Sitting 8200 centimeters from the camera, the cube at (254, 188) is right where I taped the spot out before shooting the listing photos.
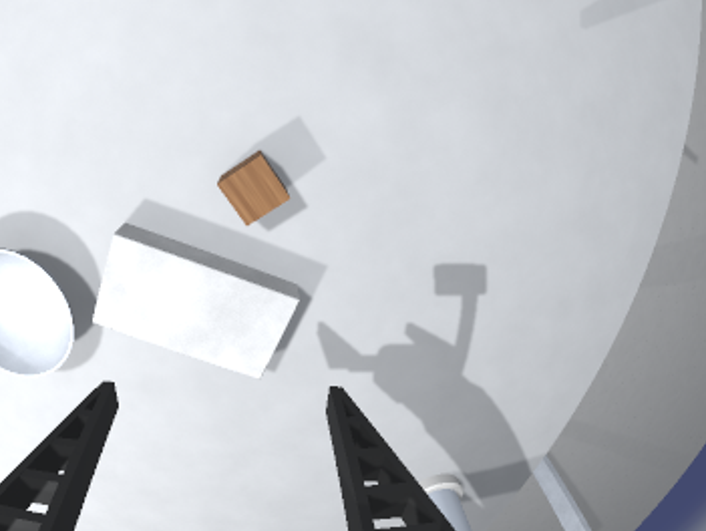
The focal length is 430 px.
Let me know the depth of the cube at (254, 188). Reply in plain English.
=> 8200 centimeters can't be right. It looks like about 32 centimeters.
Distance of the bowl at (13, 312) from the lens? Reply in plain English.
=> Its depth is about 34 centimeters.
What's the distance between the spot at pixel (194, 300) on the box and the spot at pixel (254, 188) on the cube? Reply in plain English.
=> Close to 11 centimeters.
